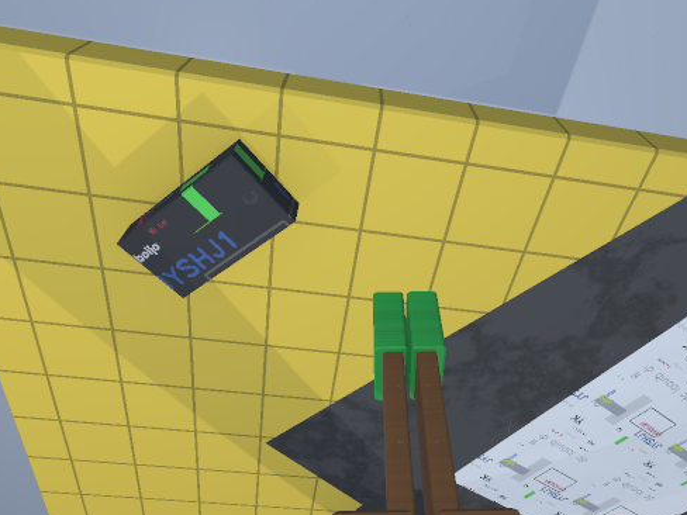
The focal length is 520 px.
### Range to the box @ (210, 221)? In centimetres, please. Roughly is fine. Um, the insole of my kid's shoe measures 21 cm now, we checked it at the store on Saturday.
~27 cm

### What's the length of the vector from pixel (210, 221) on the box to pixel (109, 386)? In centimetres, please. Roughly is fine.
~17 cm

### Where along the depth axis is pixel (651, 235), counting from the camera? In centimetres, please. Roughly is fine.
~29 cm

